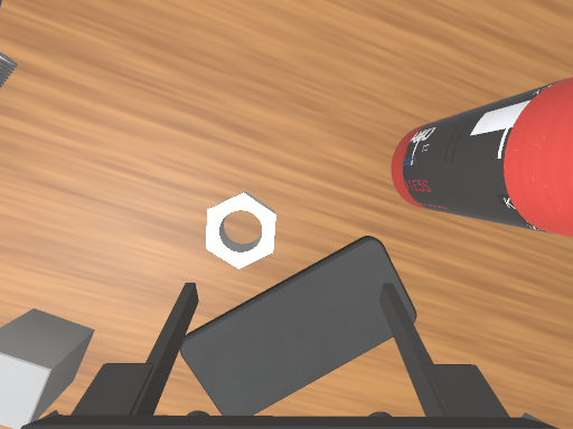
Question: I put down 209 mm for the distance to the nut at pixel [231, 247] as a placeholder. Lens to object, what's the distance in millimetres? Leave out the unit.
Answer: 164

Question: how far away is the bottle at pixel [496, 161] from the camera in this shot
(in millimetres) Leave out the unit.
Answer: 100

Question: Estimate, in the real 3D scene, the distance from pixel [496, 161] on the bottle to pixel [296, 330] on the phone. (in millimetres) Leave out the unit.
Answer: 144

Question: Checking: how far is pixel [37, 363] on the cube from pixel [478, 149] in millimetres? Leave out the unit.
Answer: 228

